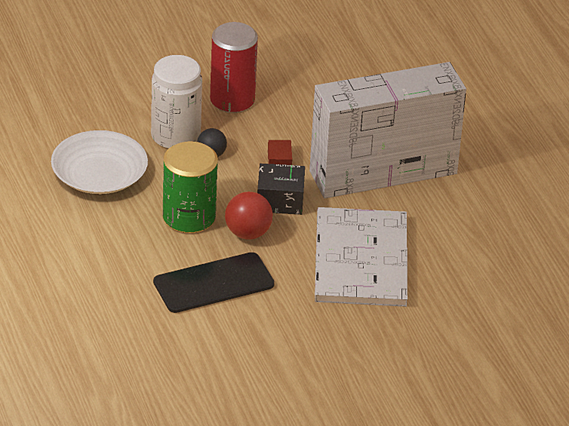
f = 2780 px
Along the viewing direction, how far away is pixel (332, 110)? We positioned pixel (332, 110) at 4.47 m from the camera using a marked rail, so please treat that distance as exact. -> From what you told me, 4.47 m.
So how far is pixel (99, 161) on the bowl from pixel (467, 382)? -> Straight line: 0.77 m.
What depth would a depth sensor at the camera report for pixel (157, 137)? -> 4.66 m.
